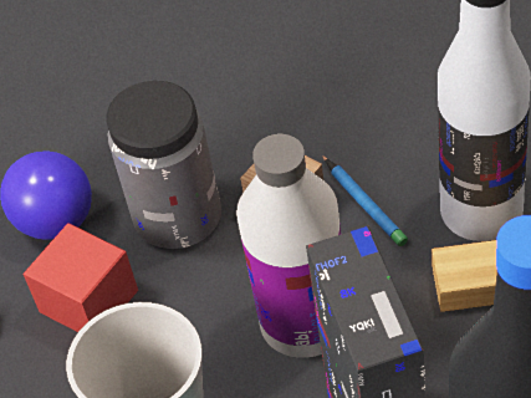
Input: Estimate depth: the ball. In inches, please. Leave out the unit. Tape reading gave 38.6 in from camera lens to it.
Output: 38.6
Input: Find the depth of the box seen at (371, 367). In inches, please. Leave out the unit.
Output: 30.5
